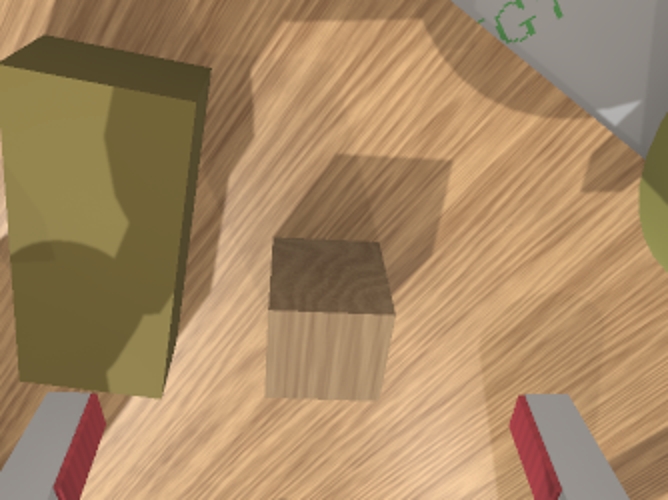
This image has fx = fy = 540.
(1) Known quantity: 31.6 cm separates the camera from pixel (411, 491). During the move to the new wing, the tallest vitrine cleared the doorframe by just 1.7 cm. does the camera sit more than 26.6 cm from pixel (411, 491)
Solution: Yes
